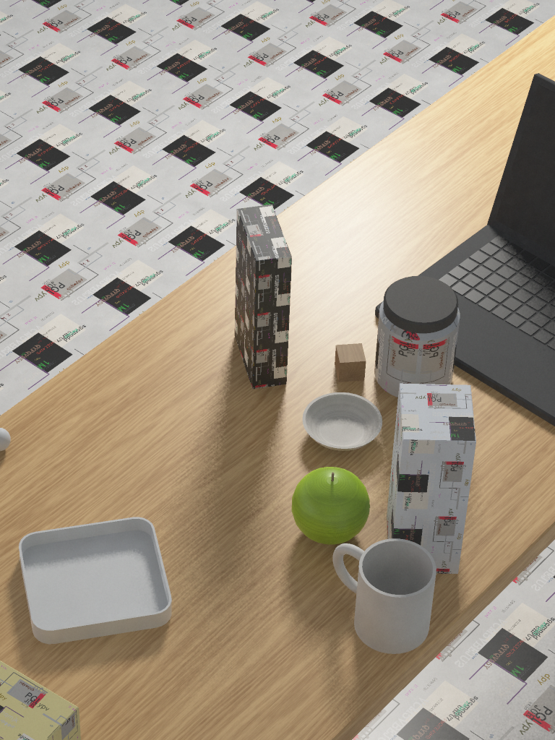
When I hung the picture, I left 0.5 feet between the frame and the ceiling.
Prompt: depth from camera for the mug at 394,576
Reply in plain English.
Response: Measured from the camera, the mug at 394,576 is 6.1 feet away.

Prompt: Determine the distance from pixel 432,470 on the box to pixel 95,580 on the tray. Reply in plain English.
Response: The 3D distance between pixel 432,470 on the box and pixel 95,580 on the tray comes to 1.1 feet.

